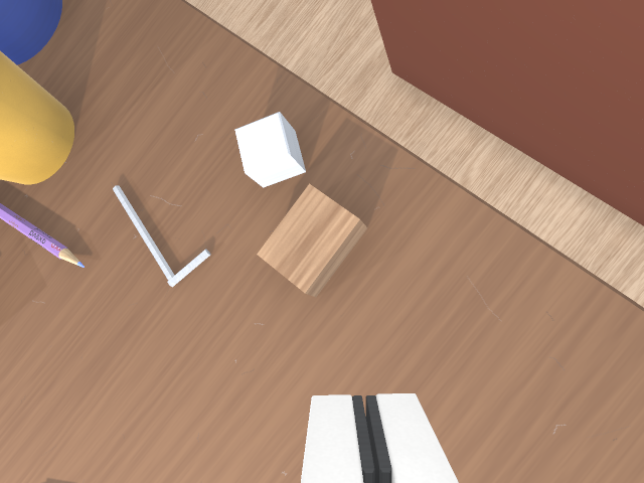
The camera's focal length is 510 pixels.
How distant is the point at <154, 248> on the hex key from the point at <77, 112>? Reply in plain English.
roughly 12.7 cm

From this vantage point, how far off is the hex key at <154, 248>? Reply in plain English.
It's about 31.1 cm away.

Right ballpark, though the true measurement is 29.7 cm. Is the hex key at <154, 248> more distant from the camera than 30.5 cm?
No

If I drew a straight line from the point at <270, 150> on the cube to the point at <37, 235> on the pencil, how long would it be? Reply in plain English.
It comes to 16.8 cm.

